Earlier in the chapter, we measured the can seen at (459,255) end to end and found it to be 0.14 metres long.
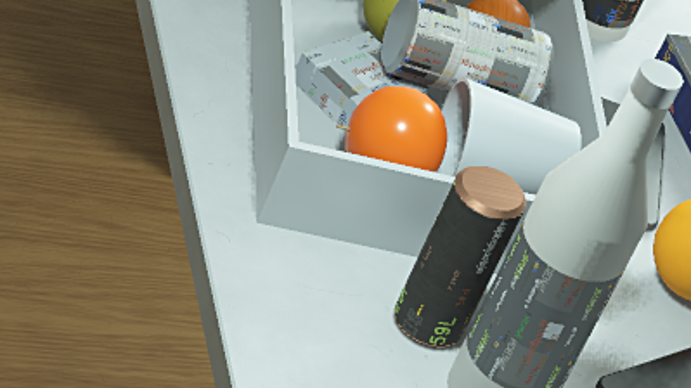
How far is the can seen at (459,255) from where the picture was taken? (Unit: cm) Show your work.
Physical span ≈ 14.0 cm, as given
Edges: (418, 342), (500, 172)
Span in the image = √((500 - 418)² + (342 - 172)²) = 189 px
Focal length ≈ 2710 px
Depth = focal length · physical span / span in the image = 2710 · 14.0 / 189 = 200.7 cm
